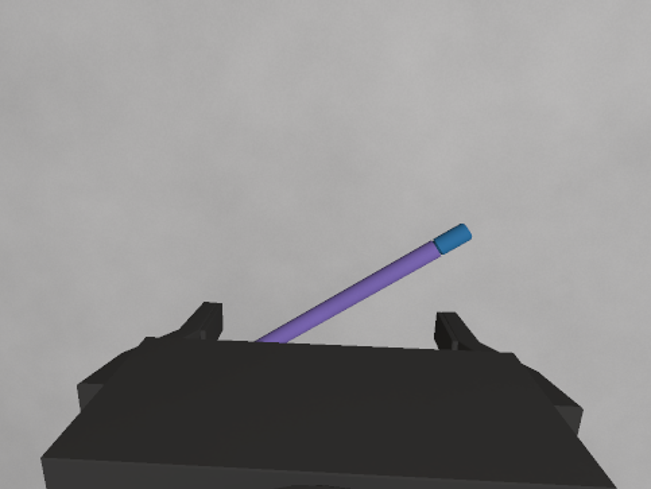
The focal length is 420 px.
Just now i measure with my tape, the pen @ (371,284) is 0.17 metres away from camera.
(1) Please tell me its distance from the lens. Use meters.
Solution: 0.17
